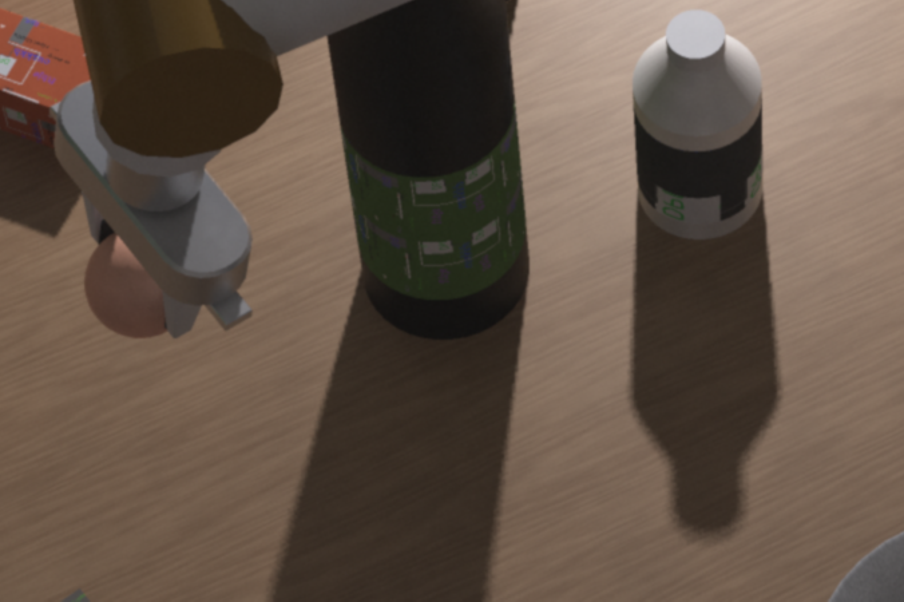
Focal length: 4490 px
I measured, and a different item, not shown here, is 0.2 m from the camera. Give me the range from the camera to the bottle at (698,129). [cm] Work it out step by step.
True size ~ 6.5 cm
Edges: (634, 124), (761, 124)
Apparent size = 761 - 634 = 127 px
Distance from the camera = focal length * true size / apparent size = 4490 * 6.5 / 127 = 229.8 cm
